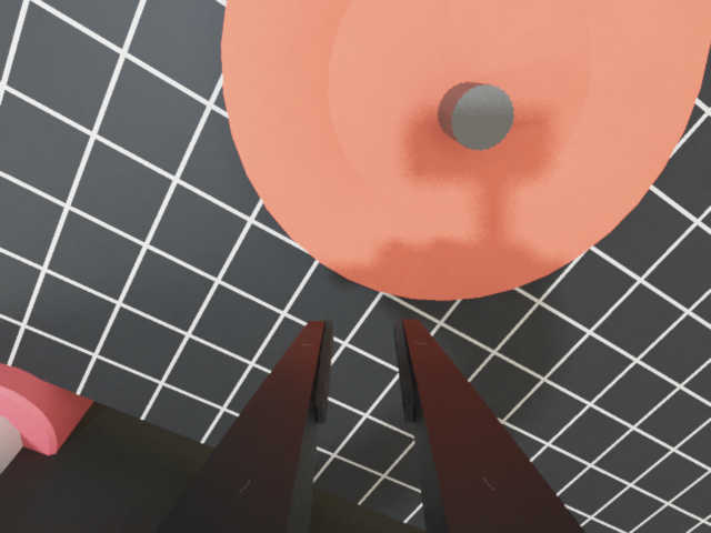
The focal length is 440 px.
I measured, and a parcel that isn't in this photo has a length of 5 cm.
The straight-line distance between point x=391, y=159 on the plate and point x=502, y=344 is 15 cm.
